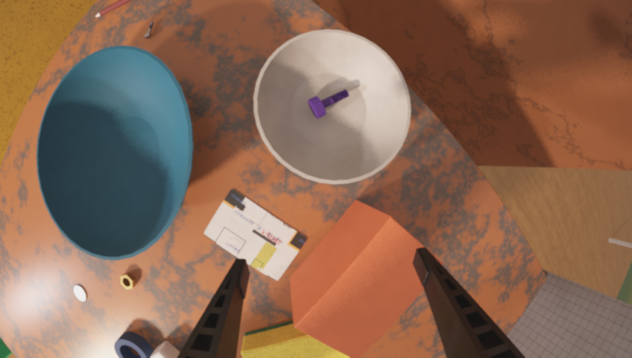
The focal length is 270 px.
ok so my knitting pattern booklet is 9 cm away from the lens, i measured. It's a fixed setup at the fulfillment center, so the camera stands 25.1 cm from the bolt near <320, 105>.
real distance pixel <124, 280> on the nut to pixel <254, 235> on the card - 18.5 cm.
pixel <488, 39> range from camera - 41.7 cm.
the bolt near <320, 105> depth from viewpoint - 25.1 cm.
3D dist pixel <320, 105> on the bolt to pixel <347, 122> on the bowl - 4.1 cm.
